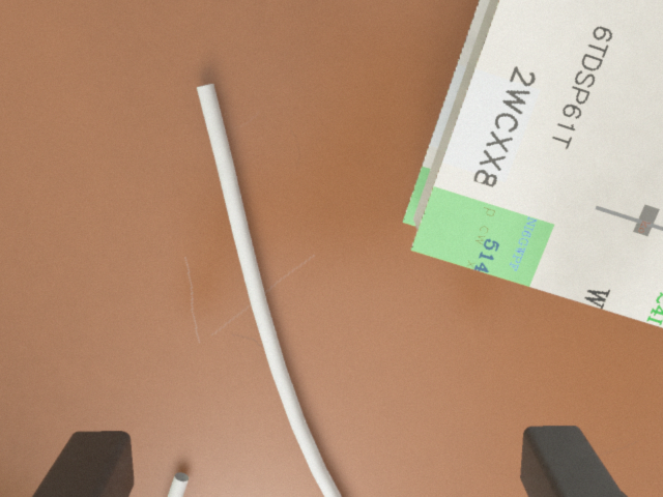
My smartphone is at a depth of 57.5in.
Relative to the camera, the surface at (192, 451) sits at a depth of 7.6in.
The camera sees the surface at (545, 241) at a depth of 6in.
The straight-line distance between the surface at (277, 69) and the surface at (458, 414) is 3.8in.
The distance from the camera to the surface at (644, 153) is 5.8in.
